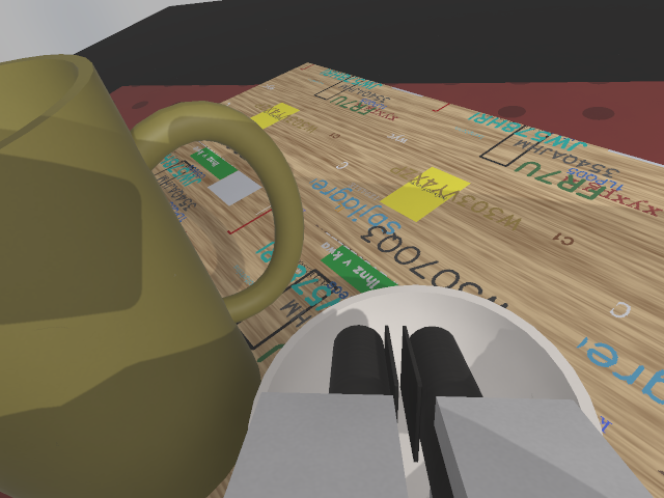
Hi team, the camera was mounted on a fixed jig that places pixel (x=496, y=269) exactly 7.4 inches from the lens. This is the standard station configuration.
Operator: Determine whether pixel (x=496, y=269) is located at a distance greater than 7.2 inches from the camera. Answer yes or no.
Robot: yes
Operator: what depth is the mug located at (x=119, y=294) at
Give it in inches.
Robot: about 3.7 inches
